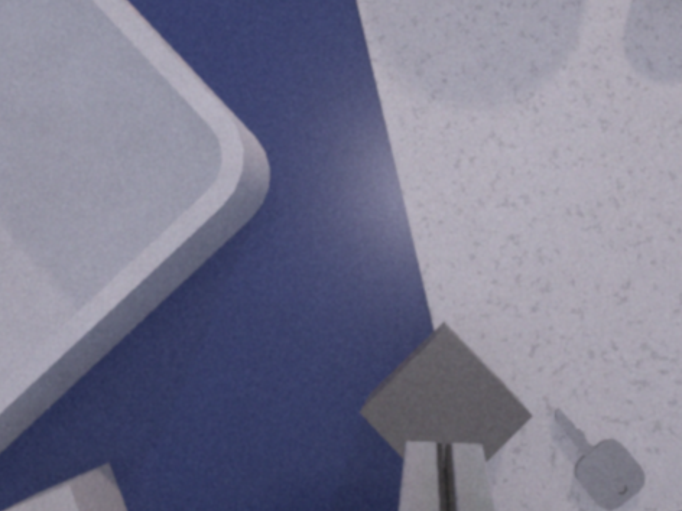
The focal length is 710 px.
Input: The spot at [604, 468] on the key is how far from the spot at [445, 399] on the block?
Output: 79mm
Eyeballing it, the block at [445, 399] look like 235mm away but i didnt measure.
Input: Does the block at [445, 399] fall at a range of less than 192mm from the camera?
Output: nope
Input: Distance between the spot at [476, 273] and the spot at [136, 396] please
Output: 147mm
